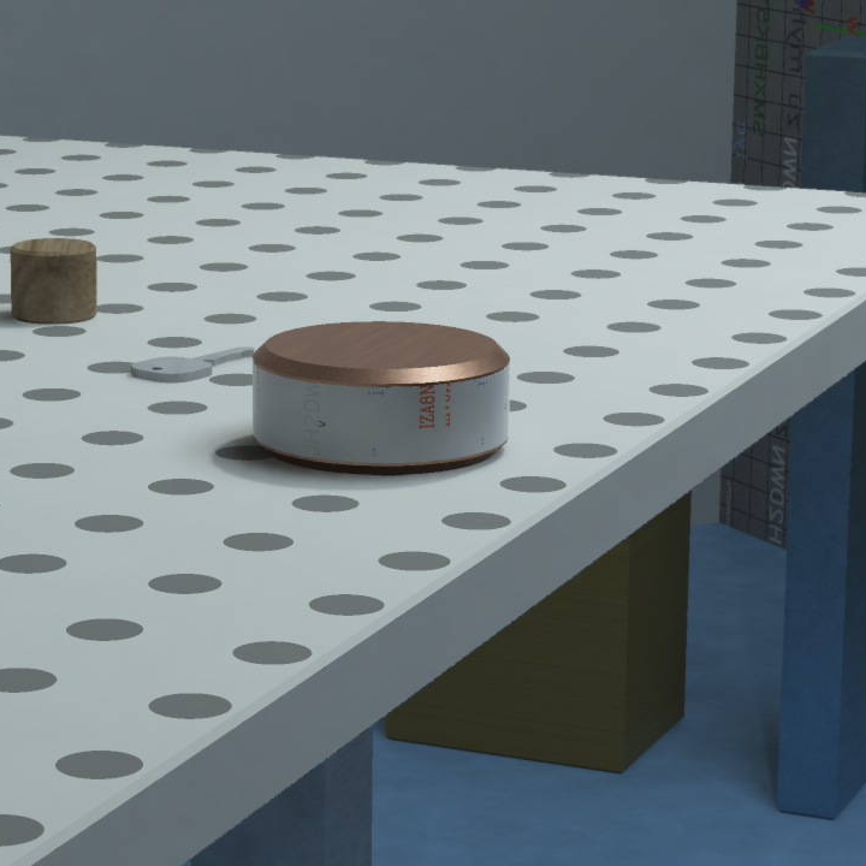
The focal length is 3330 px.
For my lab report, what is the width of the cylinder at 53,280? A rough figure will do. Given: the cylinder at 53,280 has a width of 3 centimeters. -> 3 centimeters
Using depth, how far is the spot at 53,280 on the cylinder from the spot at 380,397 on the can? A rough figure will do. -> About 25 centimeters
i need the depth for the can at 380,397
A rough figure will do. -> About 96 centimeters
